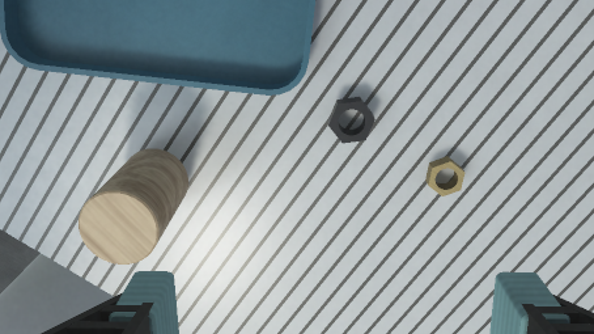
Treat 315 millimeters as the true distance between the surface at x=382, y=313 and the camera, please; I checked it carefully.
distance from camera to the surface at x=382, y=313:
315 millimeters
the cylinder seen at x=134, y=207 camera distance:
235 millimeters
